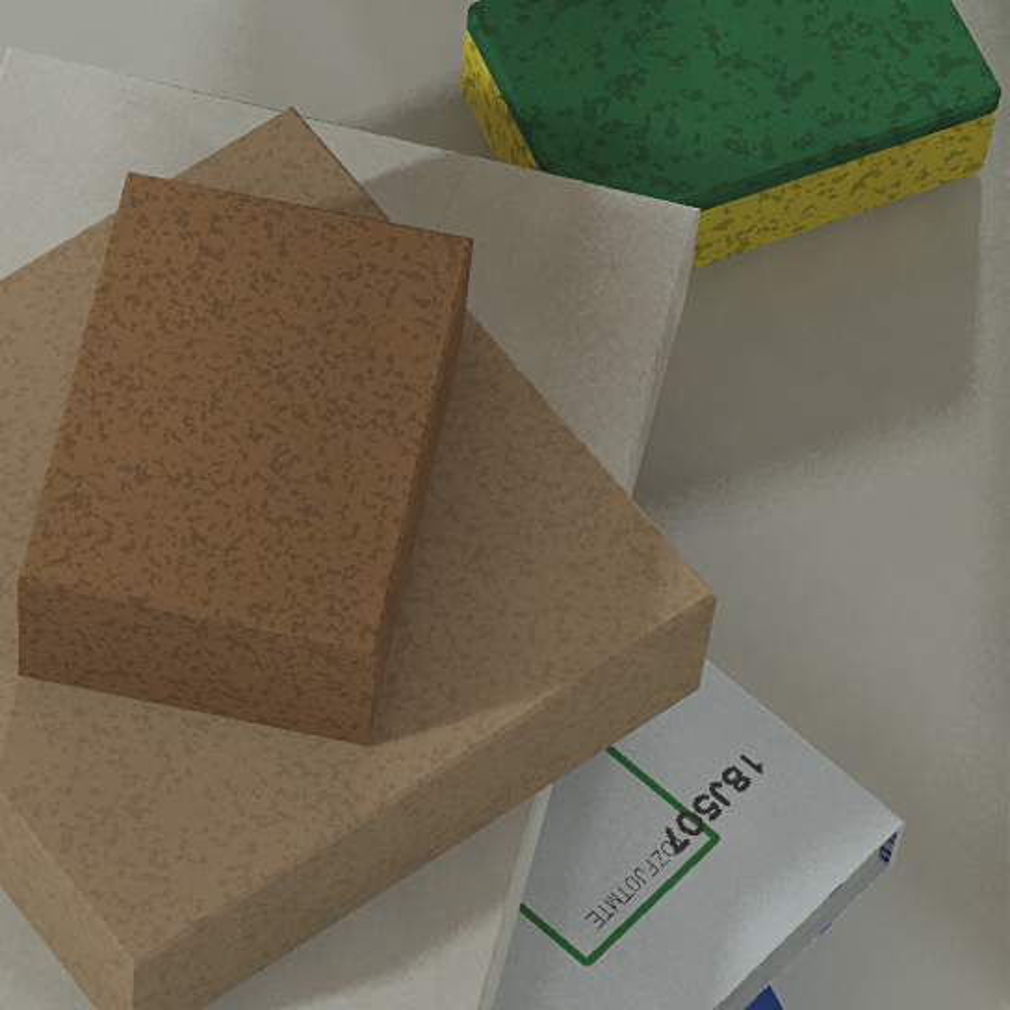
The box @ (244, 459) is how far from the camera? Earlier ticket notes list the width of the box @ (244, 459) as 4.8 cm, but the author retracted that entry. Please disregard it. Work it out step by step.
Real size: about 5.8 cm
Opposite edges: (64, 414), (424, 498)
Apparent size = sqrt((424 - 64)^2 + (498 - 414)^2) = 370 px
Focal length: about 5940 px
Distance from the camera = focal length * real size / apparent size = 5940 * 5.8 / 370 = 93.1 cm
